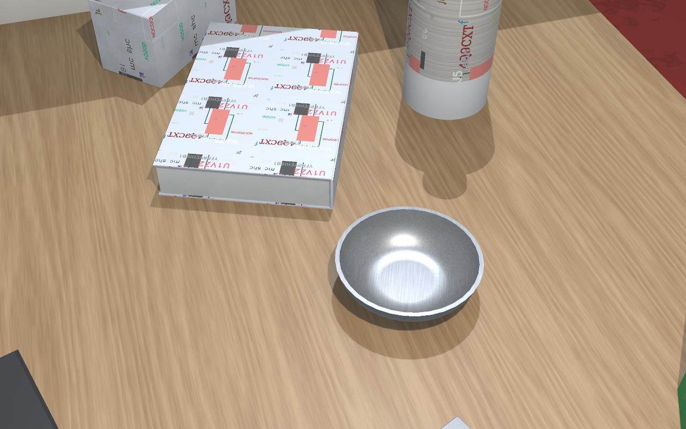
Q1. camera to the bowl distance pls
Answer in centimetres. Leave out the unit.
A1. 62.7

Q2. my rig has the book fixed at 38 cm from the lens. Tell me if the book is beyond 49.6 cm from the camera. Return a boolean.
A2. False

